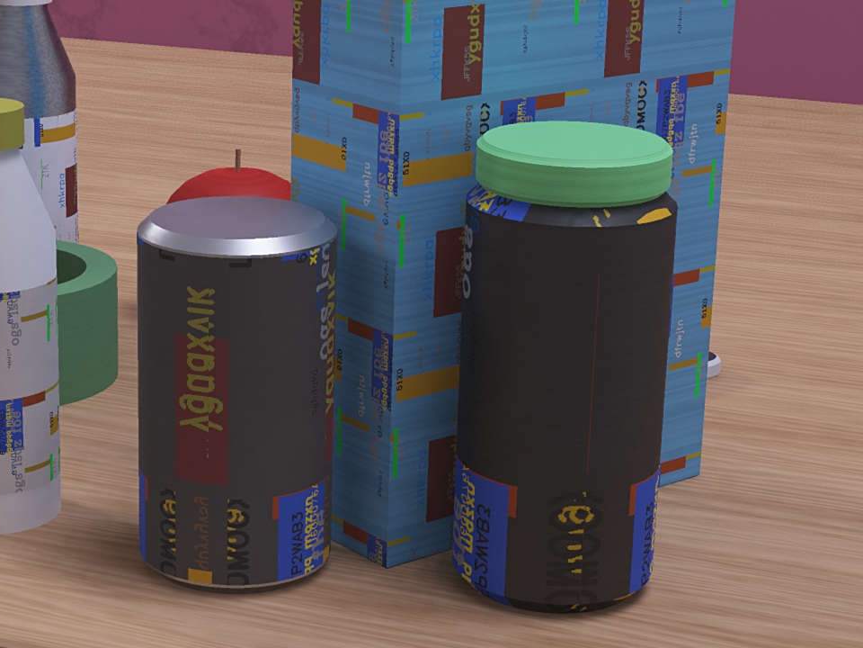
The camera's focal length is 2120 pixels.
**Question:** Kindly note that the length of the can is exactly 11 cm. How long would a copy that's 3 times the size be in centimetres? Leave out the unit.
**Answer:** 33

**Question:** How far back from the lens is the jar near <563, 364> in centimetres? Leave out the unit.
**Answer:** 55.1

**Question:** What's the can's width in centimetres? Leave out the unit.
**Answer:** 5.3

